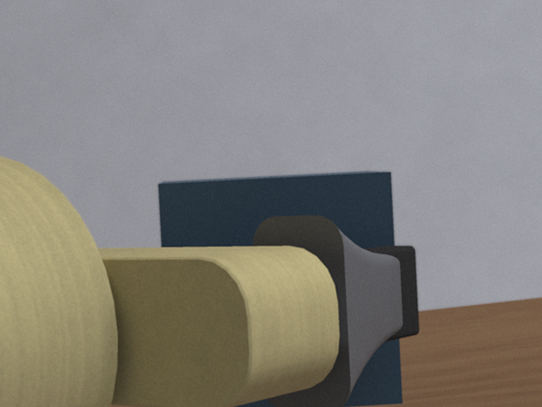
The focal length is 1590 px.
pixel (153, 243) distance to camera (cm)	128.8
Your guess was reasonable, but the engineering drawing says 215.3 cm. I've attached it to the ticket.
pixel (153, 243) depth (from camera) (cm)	215.3
